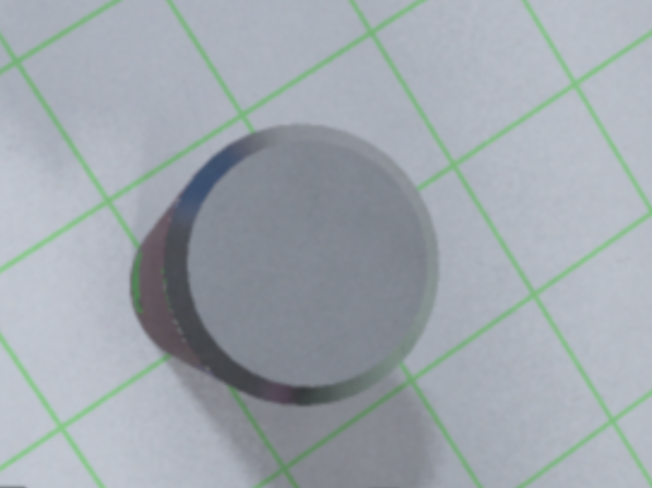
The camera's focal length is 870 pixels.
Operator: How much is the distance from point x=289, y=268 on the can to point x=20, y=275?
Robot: 14.6 centimeters
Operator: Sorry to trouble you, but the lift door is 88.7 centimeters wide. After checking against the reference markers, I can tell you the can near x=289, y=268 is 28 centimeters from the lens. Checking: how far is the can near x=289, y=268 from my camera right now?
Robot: 28 centimeters
